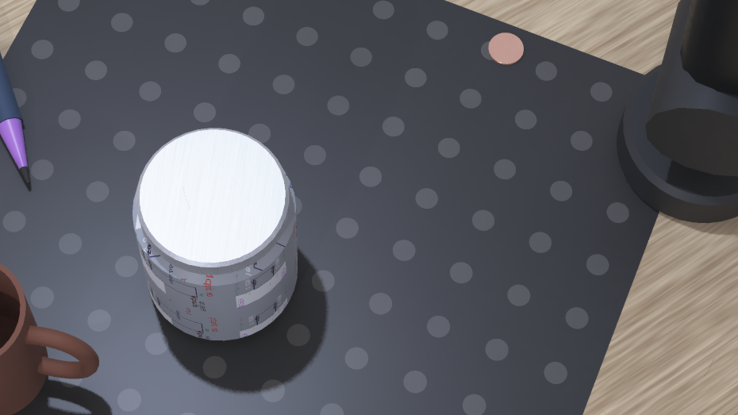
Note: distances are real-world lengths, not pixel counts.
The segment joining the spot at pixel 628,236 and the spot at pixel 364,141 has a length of 17.2 cm.
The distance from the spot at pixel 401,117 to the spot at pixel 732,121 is 22.6 cm.
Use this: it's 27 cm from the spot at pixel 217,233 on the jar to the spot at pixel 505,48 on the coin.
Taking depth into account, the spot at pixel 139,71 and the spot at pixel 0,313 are 18 cm apart.
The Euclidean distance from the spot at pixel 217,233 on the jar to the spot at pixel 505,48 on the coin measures 27 cm.
